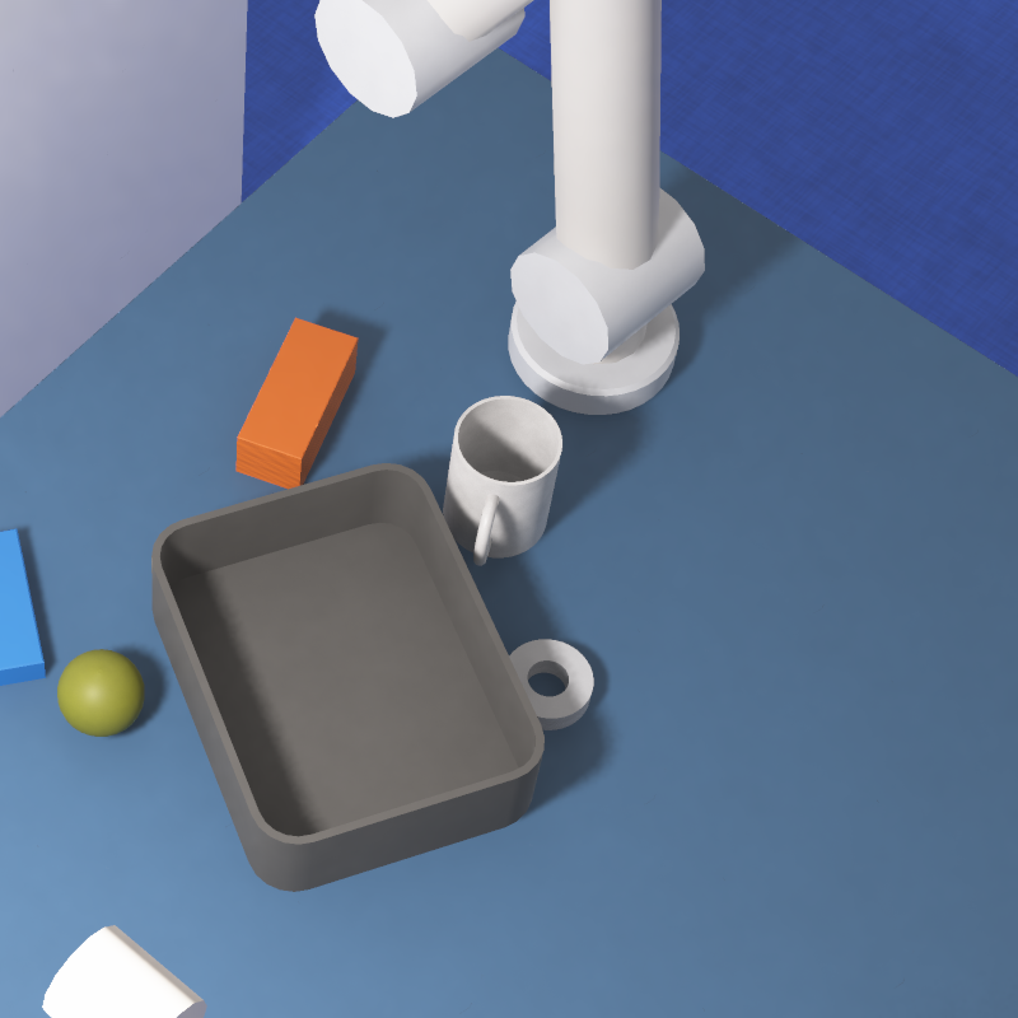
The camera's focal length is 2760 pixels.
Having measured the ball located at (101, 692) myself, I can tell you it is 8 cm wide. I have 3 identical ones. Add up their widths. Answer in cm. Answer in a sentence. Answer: That comes to 24 cm.
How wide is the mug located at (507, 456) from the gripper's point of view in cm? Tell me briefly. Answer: 10 cm wide.
